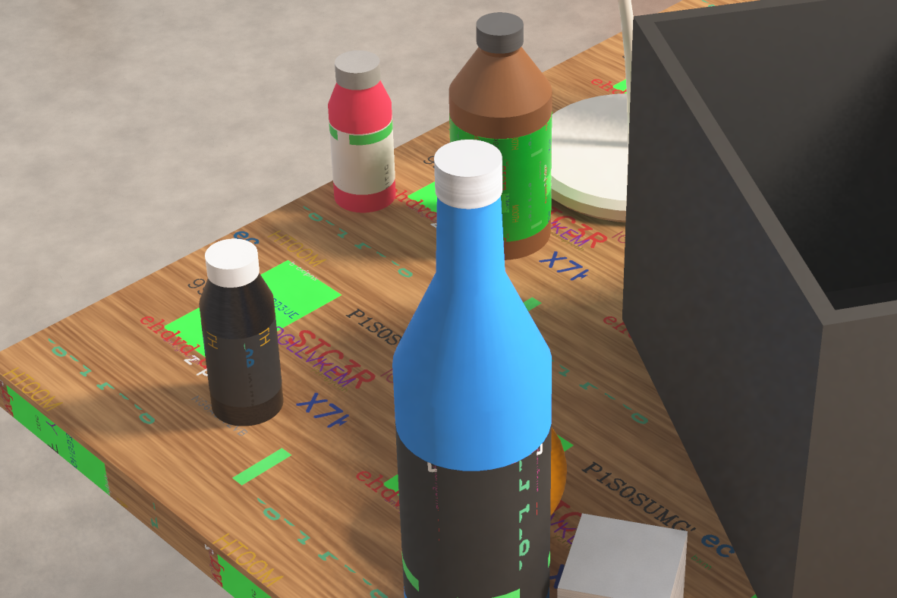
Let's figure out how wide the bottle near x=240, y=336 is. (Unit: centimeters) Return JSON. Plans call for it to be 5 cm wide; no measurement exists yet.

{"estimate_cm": 4}

